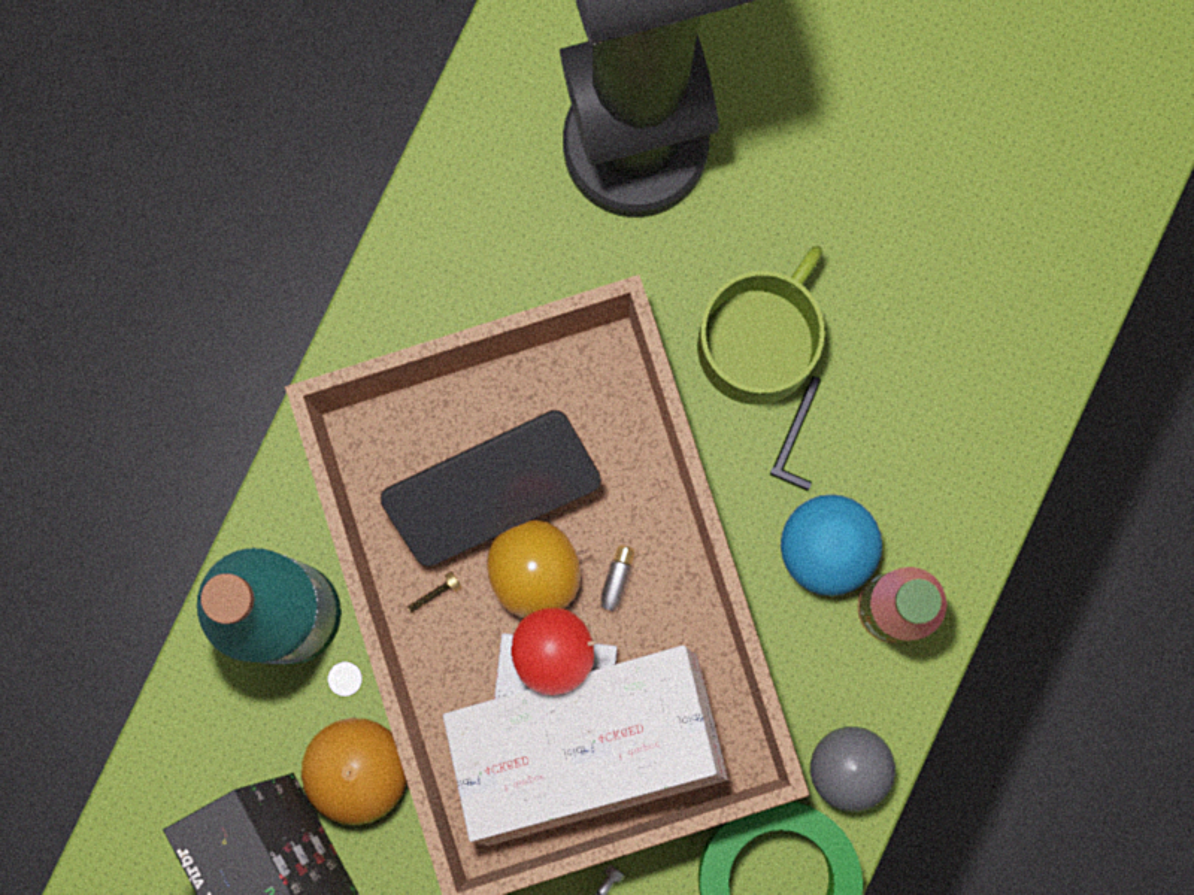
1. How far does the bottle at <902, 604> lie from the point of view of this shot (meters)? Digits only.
1.6
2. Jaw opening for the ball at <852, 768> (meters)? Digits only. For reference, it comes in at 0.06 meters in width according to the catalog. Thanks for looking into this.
0.06
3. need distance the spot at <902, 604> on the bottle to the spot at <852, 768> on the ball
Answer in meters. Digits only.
0.15
